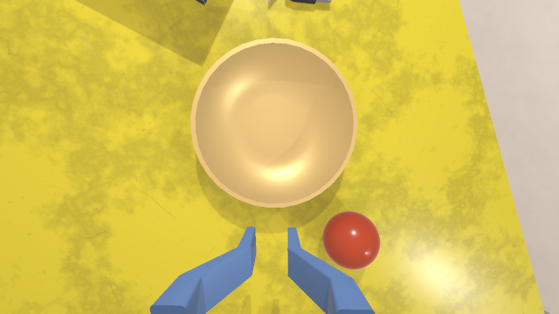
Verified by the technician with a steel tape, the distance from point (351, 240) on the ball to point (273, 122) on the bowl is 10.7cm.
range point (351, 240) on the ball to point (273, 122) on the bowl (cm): 10.7
